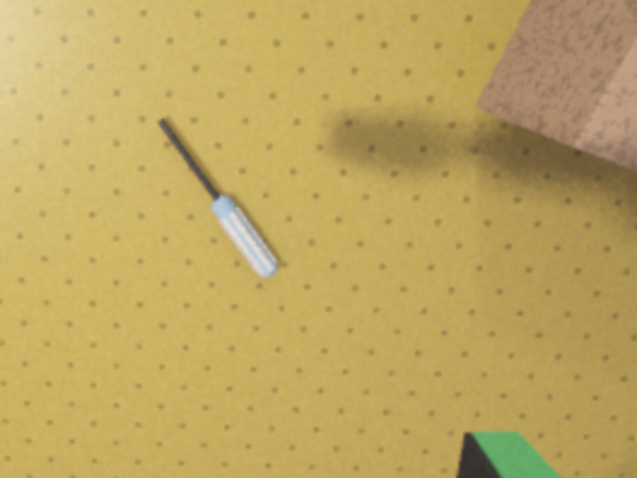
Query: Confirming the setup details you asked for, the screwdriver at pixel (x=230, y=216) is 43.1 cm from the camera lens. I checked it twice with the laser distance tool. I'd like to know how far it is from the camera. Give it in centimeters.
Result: 43.1 cm
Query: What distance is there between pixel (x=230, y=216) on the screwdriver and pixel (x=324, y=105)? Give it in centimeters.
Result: About 9.1 cm
